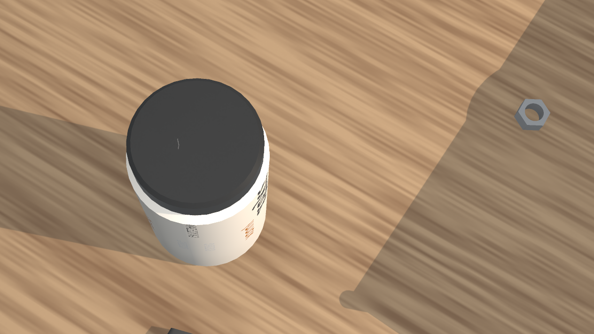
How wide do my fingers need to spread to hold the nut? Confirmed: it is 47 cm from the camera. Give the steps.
Depth ≈ 47.0 cm (from the question)
Endpoints: (519, 107), (545, 121)
Apparent span = sqrt((545 - 519)^2 + (121 - 107)^2) = 30 px
Focal length ≈ 860 px
True span = depth * apparent span / focal length = 47.0 * 30 / 860 = 1.6 cm
